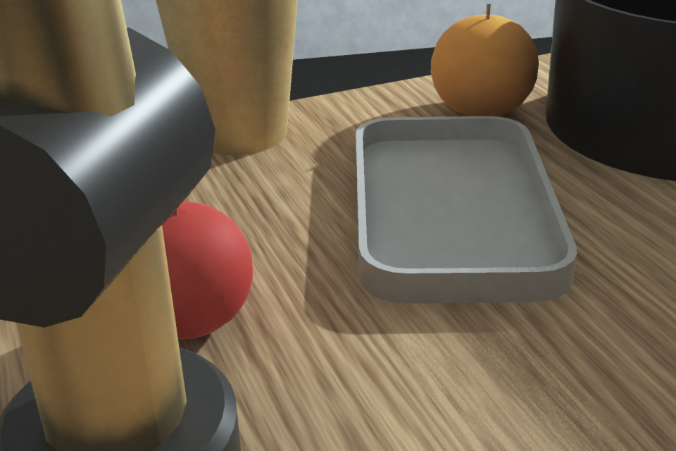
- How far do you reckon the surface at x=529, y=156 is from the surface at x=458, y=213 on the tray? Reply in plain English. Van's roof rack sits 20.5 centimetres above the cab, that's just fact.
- 6.8 centimetres
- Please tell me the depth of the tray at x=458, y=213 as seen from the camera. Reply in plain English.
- It's about 49.4 centimetres away.
